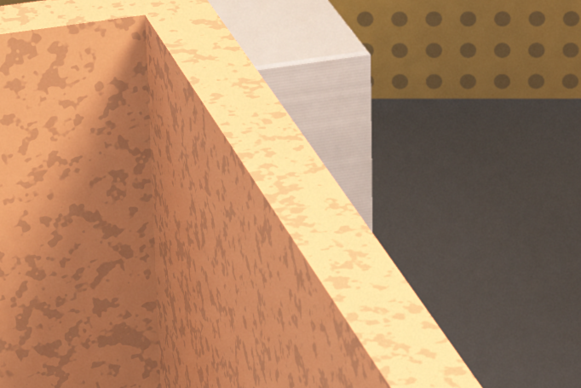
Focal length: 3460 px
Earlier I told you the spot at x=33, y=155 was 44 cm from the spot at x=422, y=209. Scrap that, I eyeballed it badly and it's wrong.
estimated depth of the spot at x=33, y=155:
46 cm
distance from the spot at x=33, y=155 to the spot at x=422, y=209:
33 cm
